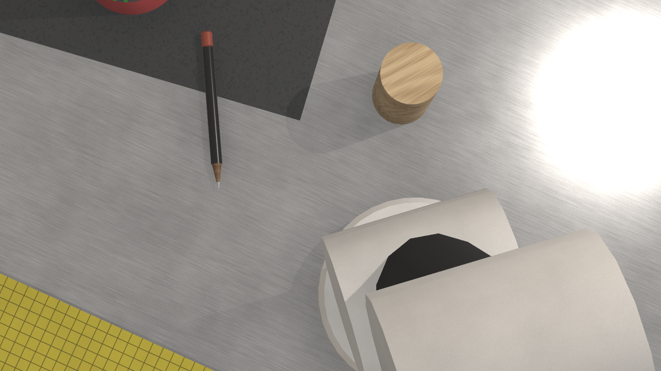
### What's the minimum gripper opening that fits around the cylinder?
0.042 metres

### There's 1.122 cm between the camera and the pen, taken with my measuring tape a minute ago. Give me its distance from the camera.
I think there's been a mix-up: it looks like 1.122 metres, not 1.122 cm.

